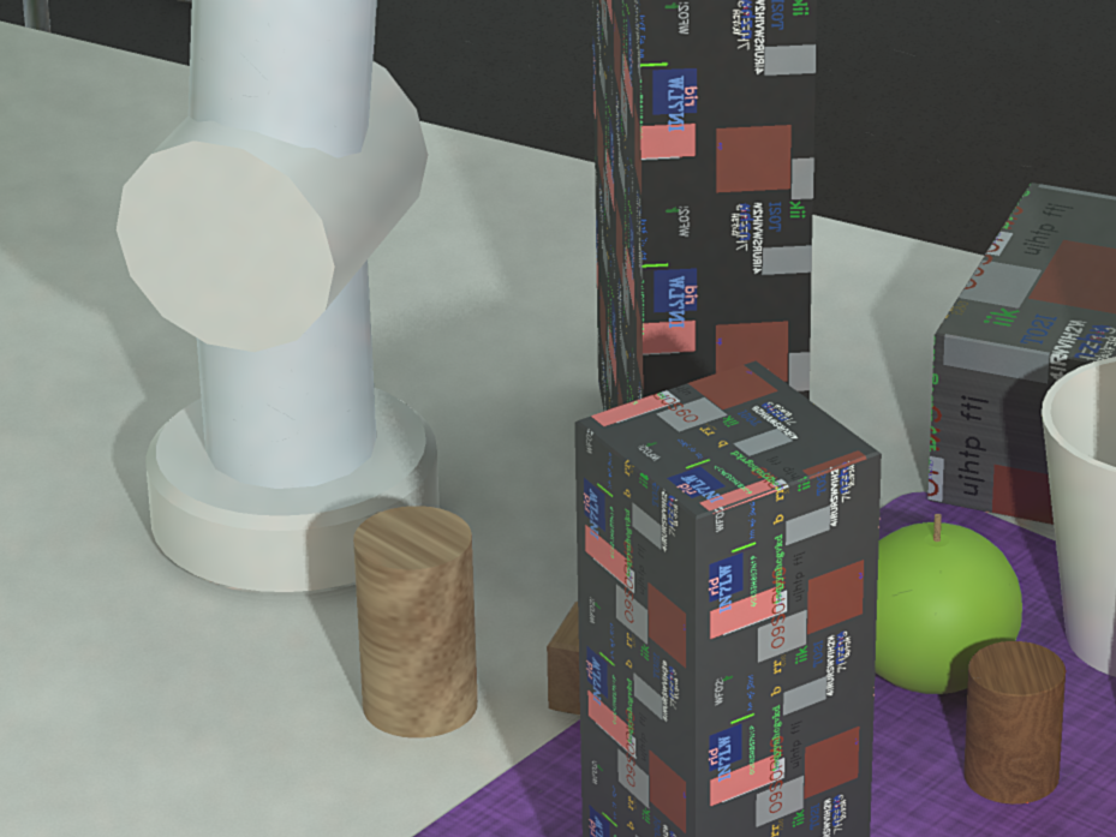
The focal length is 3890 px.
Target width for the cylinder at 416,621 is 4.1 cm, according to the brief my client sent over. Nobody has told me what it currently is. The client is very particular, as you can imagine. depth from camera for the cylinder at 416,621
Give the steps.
Real size ≈ 4.0 cm
Endpoints: (358, 624), (473, 619)
Size in the image = √((473 − 358)² + (624 − 619)²) = 115 px
Depth = focal length × real size / size in the image = 3890 × 4.0 / 115 = 135.3 cm
